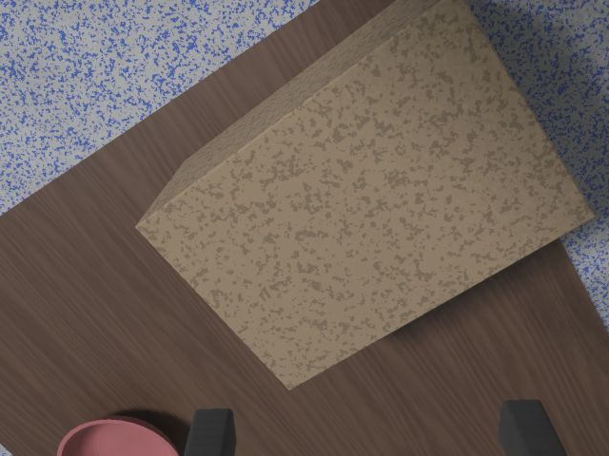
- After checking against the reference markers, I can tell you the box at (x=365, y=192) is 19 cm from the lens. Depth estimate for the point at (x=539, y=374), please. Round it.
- 30 cm
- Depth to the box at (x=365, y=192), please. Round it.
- 19 cm
